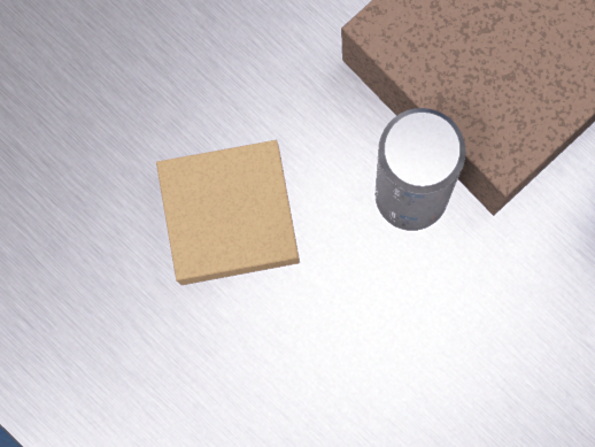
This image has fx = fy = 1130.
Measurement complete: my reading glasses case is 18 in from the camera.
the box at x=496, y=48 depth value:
29.9 in
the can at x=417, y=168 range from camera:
26.7 in
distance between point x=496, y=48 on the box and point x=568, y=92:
2.2 in
